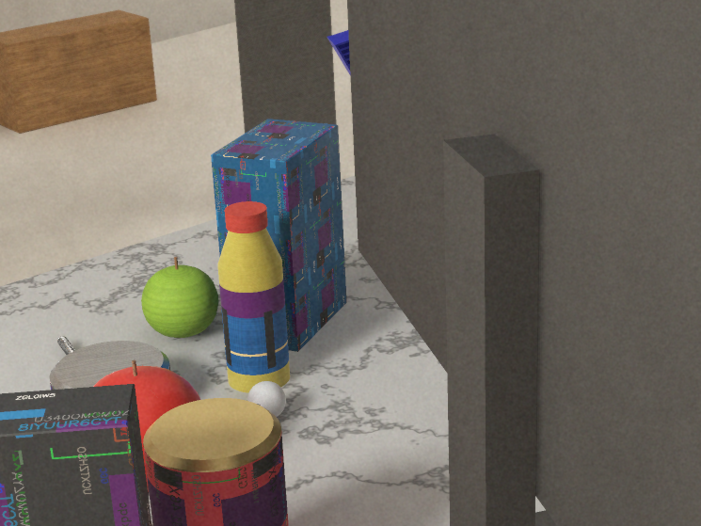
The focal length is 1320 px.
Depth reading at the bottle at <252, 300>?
94.8 centimeters
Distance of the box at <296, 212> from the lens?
100.3 centimeters
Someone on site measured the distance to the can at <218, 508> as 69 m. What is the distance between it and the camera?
I think there's been a mix-up: it looks like 69 centimeters, not 69 m.
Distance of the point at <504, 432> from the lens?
60.7 centimeters
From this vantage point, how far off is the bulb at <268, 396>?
92.5 centimeters
